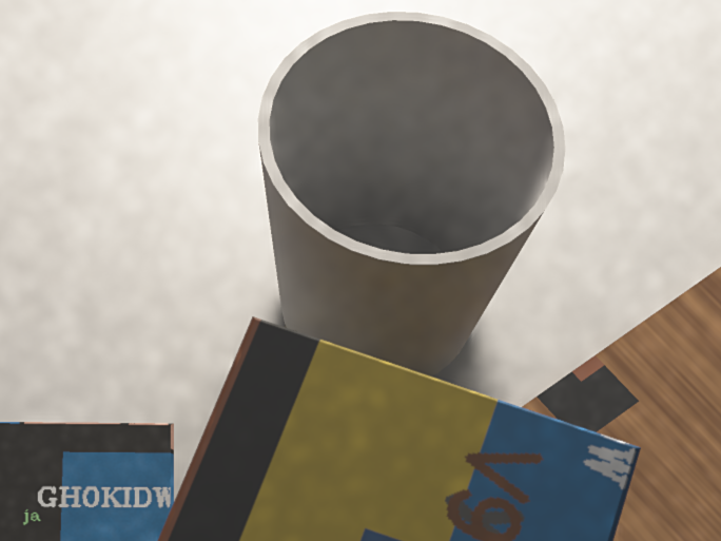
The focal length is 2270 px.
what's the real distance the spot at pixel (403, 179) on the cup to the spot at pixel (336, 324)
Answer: 2.4 in
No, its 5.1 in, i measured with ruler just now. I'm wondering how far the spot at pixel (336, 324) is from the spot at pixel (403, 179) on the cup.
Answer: 5.1 in
